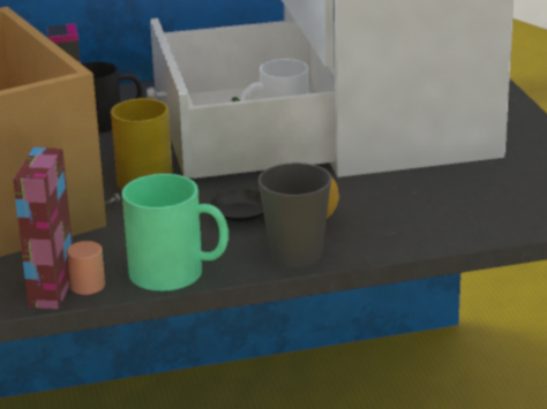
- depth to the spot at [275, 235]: 5.7 feet
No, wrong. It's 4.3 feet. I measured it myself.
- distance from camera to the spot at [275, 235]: 4.3 feet
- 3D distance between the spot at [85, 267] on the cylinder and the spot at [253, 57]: 1.6 feet
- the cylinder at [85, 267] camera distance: 4.2 feet
